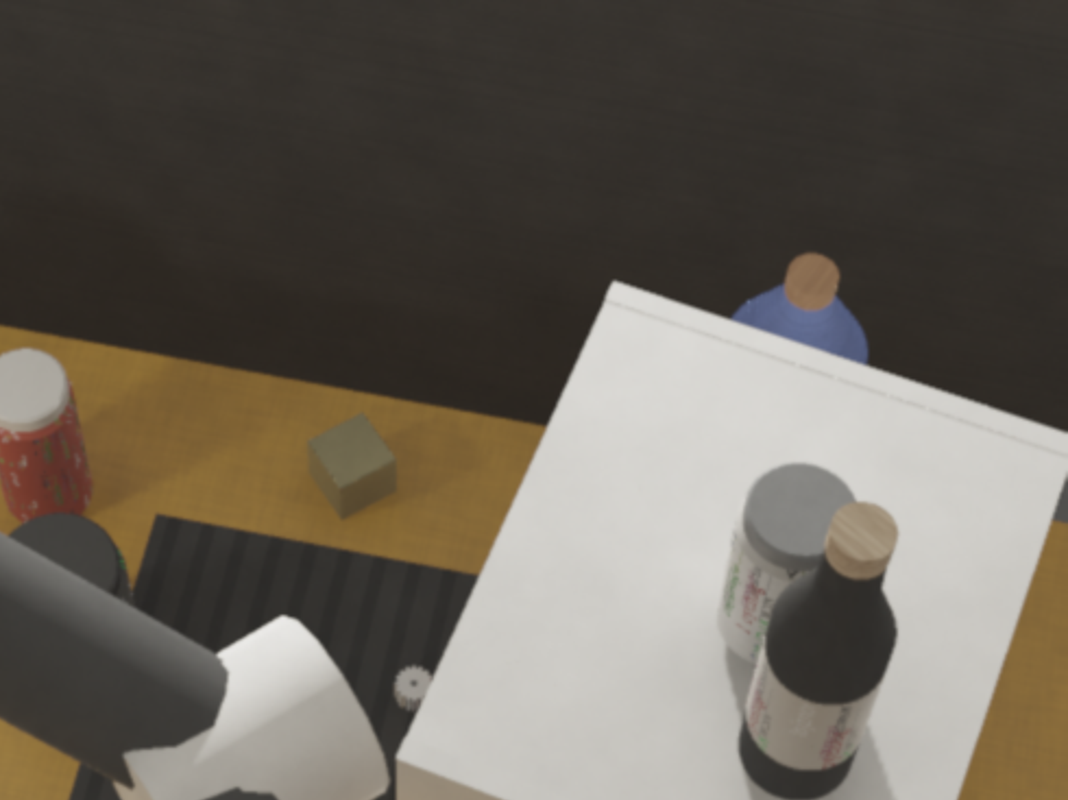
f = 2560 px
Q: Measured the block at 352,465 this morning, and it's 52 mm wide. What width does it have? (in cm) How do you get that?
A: Actual span ≈ 5.2 cm (given)
Answer: 5.2 cm
